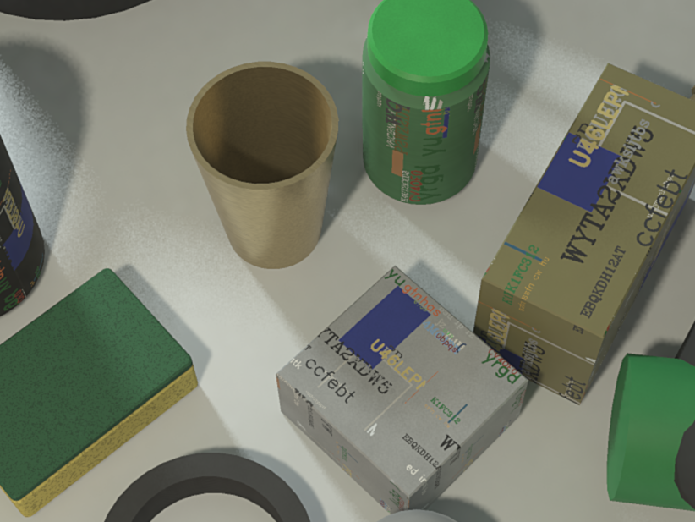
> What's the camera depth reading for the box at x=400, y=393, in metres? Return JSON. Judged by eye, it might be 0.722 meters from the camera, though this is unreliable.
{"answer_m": 0.645}
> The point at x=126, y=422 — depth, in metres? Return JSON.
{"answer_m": 0.668}
